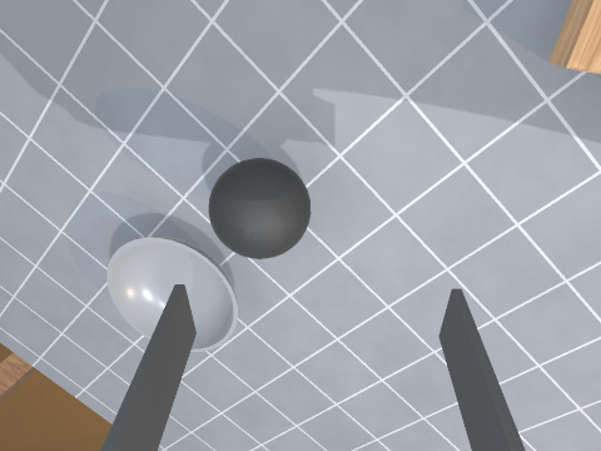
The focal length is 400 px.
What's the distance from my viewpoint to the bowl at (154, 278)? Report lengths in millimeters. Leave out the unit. 318
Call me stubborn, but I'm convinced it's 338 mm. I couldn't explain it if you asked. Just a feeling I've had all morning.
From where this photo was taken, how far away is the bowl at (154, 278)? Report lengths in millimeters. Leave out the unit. 318
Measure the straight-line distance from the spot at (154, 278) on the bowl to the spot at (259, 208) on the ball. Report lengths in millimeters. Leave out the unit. 151
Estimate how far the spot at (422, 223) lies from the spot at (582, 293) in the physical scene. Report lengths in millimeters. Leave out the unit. 111
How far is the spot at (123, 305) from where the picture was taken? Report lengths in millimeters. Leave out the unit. 312
